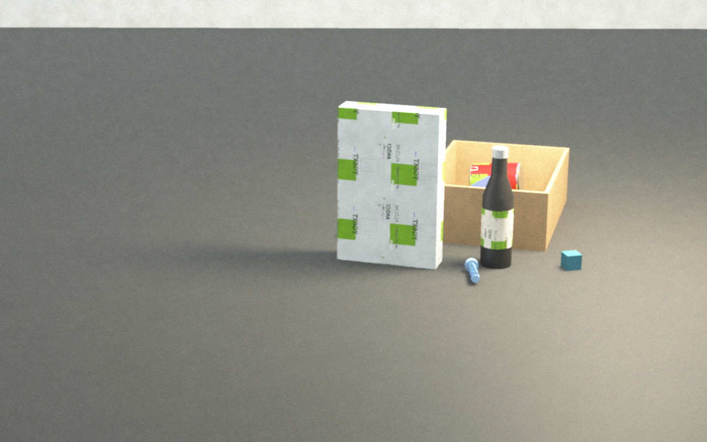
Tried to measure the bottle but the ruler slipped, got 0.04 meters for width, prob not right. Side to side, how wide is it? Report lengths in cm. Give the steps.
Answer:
Distance from the camera ≈ 266.1 cm
Edges: (482, 206), (513, 208)
Span in pixels = √((513 − 482)² + (208 − 206)²) = 31 px
Focal length ≈ 1410 px
Physical span = distance from the camera × span in pixels ÷ focal length = 266.1 × 31 ÷ 1410 = 5.9 cm
